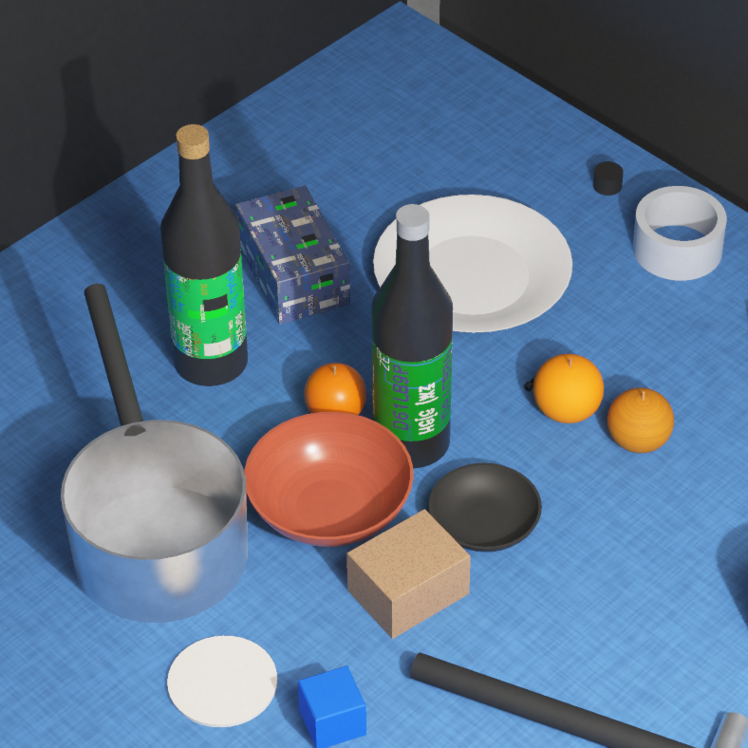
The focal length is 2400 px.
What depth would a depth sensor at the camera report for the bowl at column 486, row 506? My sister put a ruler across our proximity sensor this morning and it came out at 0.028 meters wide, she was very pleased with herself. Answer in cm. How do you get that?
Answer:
Actual span ~ 9.7 cm
Edge pixels: (453, 470), (522, 539)
Span in the image = sqrt((522 - 453)**2 + (539 - 470)**2) = 98 px
Depth = focal length * actual span / span in the image = 2400 * 9.7 / 98 = 237.6 cm
